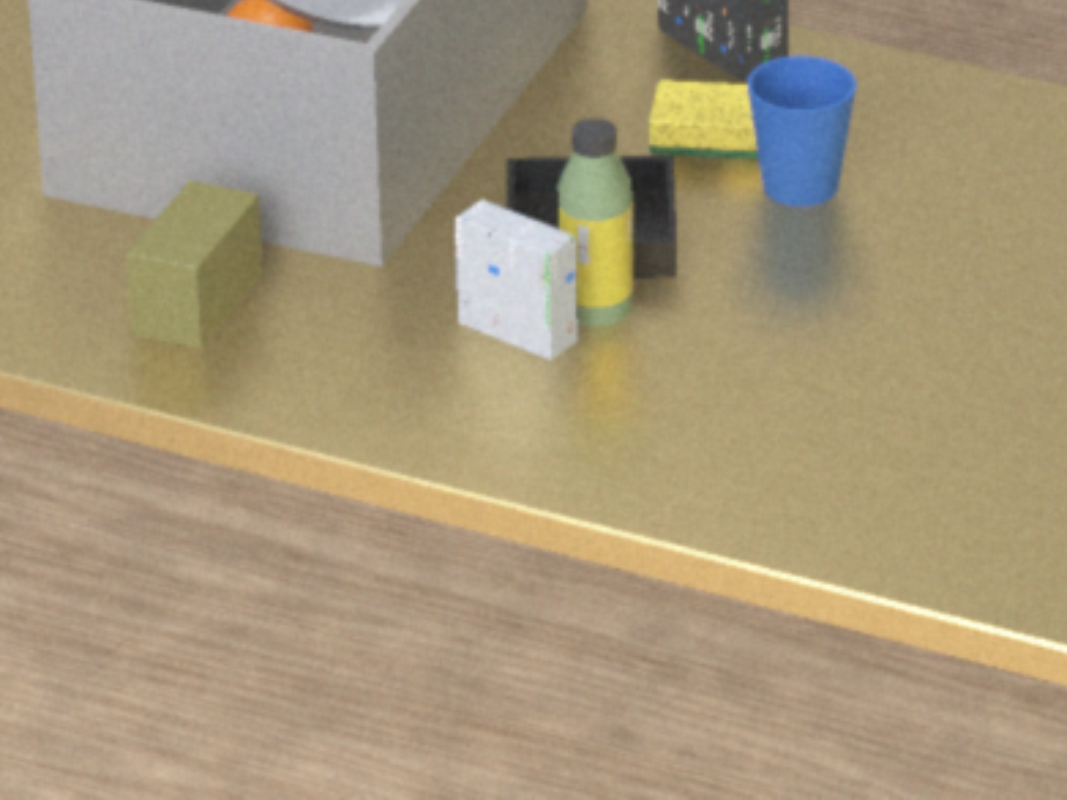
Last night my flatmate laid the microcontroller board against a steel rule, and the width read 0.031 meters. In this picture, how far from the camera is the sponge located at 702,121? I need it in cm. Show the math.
Physical size: about 7.1 cm
Edges: (650, 120), (751, 120)
Size in pixels = 751 - 650 = 101 px
Focal length: about 5600 px
Distance from the camera = focal length * physical size / size in pixels = 5600 * 7.1 / 101 = 393.7 cm
